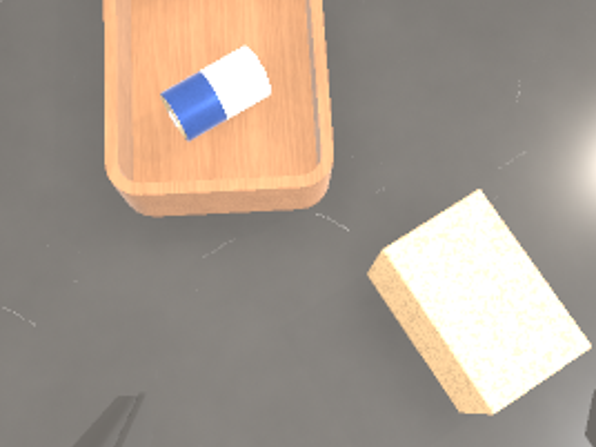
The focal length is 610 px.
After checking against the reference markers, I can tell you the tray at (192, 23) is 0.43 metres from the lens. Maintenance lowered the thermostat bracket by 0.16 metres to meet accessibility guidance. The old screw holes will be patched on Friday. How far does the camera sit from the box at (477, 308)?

Depth: 0.316 metres.

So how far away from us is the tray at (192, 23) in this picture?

The stated value is 0.43 metres.

